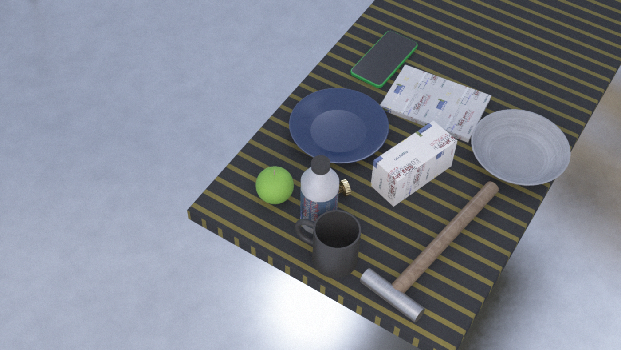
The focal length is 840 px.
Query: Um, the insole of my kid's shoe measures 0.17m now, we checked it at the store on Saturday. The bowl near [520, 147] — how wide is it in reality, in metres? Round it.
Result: 0.2m
